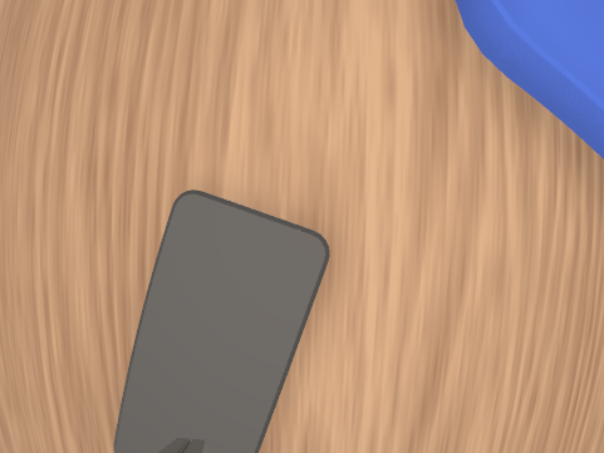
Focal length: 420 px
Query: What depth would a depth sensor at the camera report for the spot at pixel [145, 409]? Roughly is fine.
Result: 18 cm
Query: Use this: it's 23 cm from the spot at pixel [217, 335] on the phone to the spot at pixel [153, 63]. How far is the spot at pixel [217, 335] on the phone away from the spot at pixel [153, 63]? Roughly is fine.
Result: 23 cm
